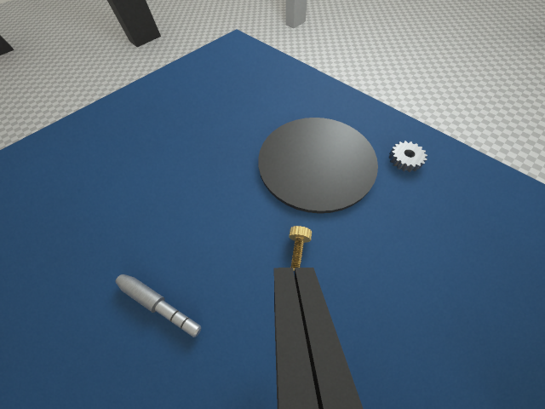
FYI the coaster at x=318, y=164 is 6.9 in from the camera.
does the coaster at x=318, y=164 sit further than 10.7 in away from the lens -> No
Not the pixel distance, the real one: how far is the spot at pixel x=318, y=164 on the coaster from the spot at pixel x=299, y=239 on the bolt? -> About 2.6 in
